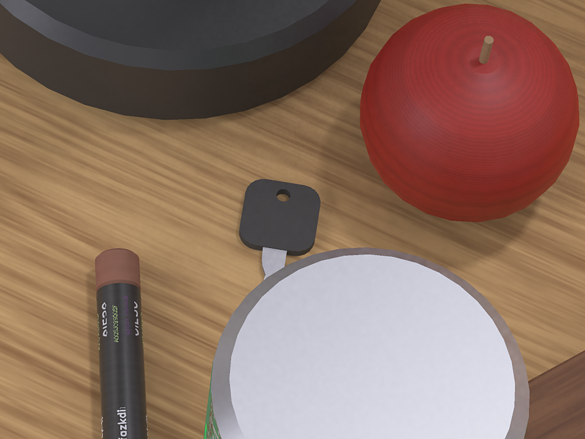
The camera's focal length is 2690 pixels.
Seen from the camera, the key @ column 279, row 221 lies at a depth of 75.9 centimeters.
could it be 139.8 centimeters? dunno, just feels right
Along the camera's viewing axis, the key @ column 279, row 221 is 75.9 centimeters out.
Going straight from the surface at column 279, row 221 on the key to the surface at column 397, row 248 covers 3.4 centimeters.
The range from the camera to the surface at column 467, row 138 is 72.2 centimeters.
